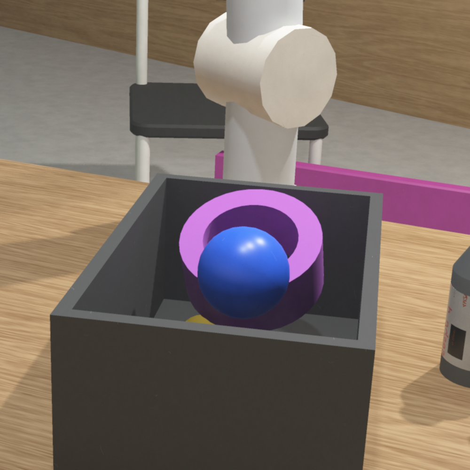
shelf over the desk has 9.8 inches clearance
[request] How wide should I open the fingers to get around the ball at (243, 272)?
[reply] Approx. 2.6 inches.
